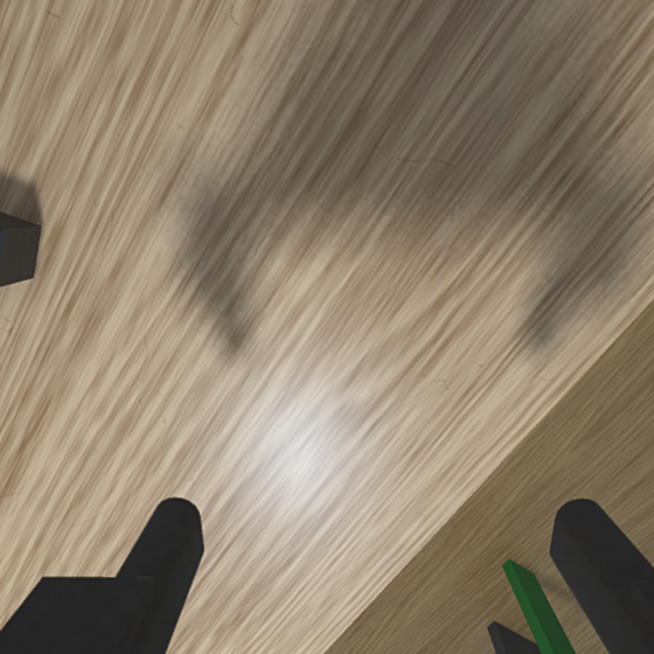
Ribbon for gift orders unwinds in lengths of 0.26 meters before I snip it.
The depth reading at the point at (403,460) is 0.17 meters.
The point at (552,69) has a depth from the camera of 0.12 meters.
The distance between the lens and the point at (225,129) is 0.13 meters.
